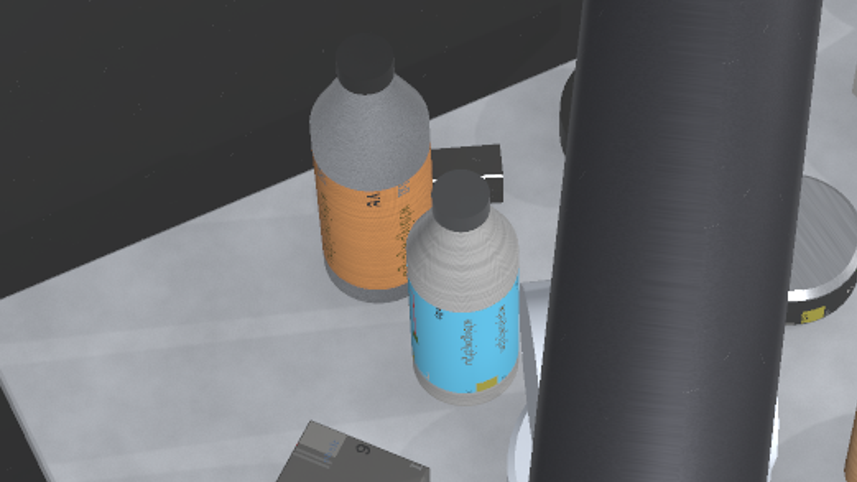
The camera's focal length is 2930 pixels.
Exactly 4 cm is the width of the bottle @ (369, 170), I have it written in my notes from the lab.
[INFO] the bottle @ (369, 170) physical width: 4 cm.
